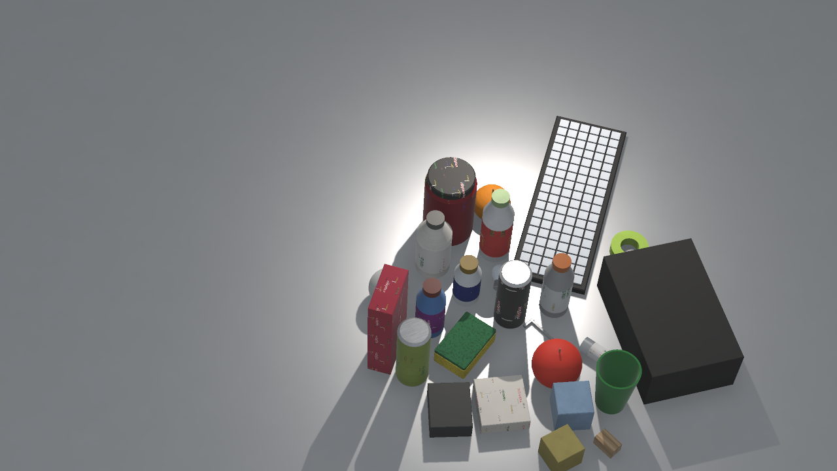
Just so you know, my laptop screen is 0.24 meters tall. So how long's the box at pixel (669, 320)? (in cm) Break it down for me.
Depth ≈ 246.5 cm
Edges: (641, 248), (698, 392)
Apparent span = √((698 − 641)² + (392 − 248)²) = 155 px
Focal length ≈ 1520 px
Actual span = depth × apparent span / focal length = 246.5 × 155 / 1520 = 25.1 cm
